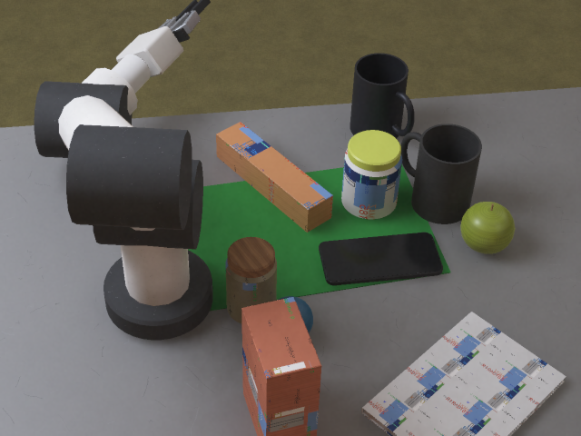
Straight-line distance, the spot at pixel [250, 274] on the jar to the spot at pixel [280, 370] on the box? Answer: 19.4 centimetres
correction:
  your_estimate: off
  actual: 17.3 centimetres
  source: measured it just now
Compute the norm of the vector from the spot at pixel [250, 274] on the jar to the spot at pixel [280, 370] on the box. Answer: 17.3 centimetres
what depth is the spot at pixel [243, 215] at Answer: 126.7 centimetres
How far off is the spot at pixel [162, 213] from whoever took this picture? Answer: 91.5 centimetres
